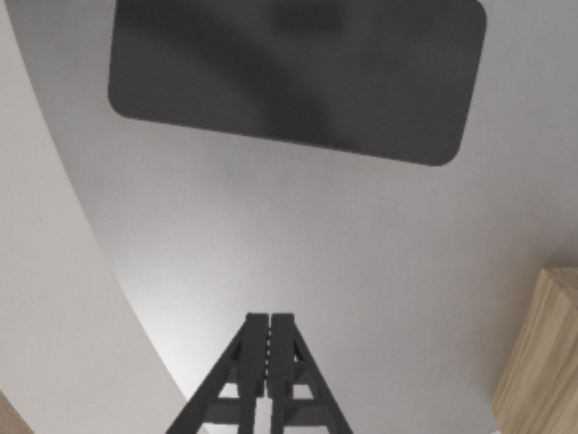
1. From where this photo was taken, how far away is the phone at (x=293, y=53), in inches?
6.6
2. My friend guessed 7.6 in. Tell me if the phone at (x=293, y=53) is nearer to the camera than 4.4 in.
No
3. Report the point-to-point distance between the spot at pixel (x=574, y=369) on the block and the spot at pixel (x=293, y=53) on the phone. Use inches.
7.2
